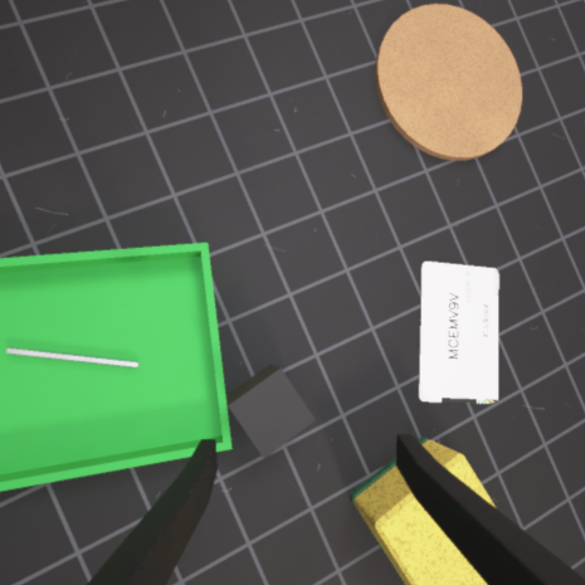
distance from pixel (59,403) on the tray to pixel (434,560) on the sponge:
0.2 meters
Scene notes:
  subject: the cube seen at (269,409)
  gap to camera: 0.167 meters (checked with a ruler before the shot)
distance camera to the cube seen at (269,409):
0.167 meters
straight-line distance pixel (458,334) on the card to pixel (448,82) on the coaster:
0.163 meters
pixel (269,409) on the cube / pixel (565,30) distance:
0.339 meters
